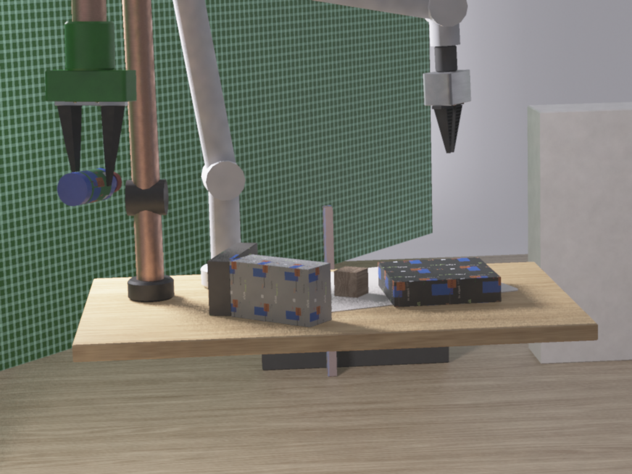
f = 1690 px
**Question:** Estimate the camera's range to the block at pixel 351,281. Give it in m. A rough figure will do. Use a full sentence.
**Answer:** The distance between the lens and the block at pixel 351,281 is 2.9 m.

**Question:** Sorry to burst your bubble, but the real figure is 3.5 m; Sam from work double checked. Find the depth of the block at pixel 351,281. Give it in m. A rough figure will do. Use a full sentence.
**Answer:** The scene depth at the block at pixel 351,281 is 3.5 m.

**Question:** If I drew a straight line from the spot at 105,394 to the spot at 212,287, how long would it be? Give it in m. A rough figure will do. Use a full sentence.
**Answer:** Measured point to point, the spot at 105,394 and the spot at 212,287 are 3.3 m apart.

